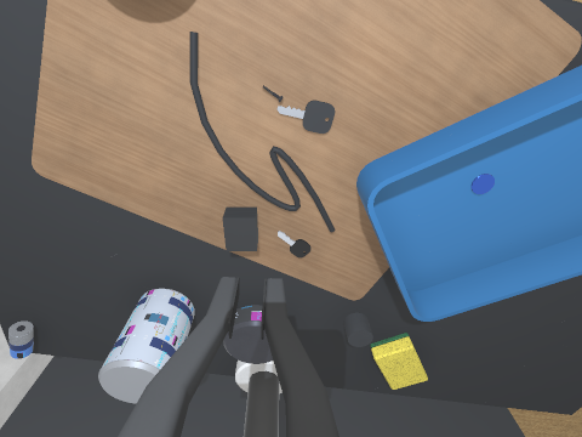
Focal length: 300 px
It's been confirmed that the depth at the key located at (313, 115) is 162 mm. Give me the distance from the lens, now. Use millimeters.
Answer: 162 mm
